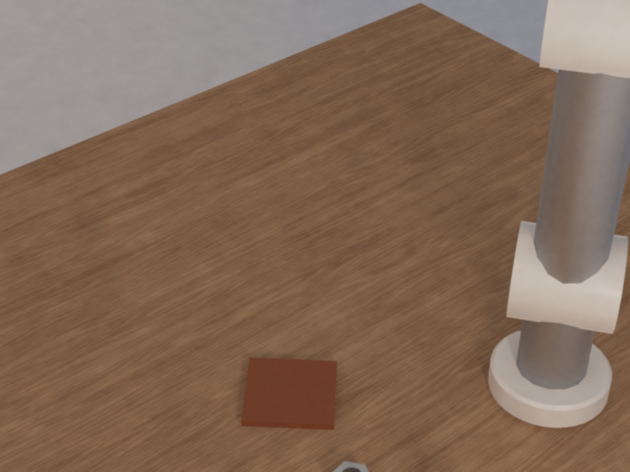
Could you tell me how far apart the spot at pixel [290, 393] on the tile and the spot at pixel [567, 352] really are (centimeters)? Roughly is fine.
32 cm
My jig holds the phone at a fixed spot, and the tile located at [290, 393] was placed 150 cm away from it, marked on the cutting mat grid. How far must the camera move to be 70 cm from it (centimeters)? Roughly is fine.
80 cm
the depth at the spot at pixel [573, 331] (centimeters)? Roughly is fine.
142 cm
